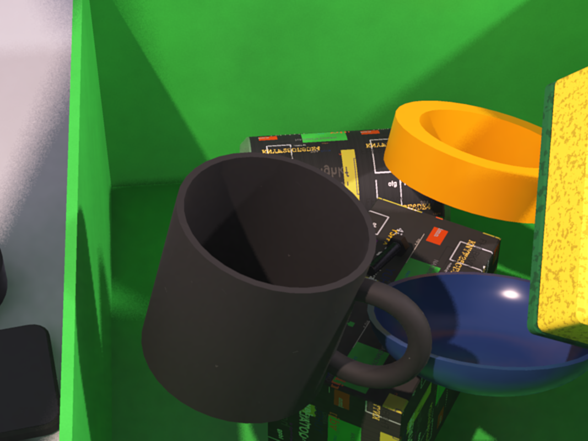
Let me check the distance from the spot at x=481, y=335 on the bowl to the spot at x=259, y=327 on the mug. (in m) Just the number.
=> 0.15
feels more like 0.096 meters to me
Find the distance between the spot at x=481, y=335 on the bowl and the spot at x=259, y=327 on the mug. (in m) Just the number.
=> 0.15
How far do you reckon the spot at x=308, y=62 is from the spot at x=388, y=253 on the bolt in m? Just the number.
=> 0.163
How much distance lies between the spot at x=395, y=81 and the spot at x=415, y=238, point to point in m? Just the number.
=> 0.142
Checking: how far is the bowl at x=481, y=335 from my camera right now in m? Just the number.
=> 0.67
